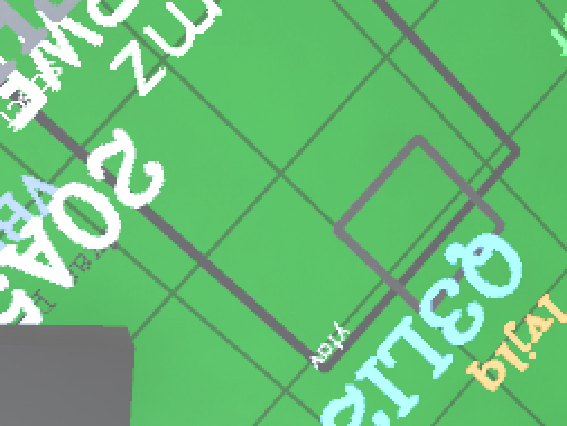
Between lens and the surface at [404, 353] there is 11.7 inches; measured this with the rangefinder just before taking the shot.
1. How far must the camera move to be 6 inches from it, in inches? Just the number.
5.7
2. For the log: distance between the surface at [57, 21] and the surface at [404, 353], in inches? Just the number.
5.8
